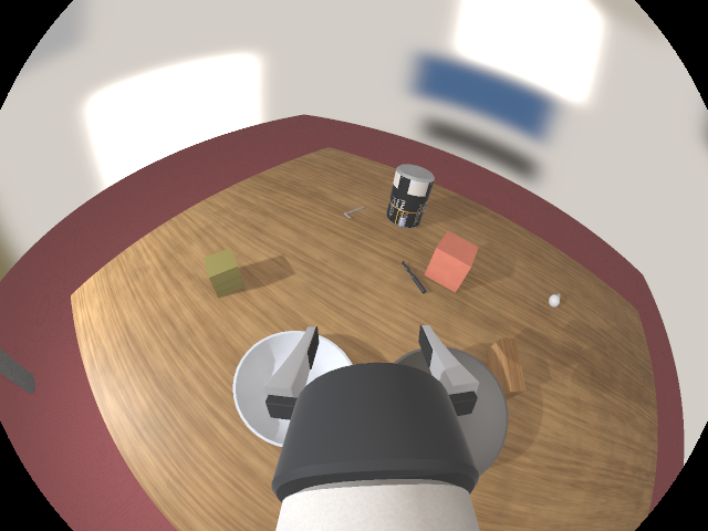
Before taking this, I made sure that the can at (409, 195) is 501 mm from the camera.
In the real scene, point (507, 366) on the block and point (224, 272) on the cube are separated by 457 mm, point to point.
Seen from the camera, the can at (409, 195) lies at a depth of 501 mm.
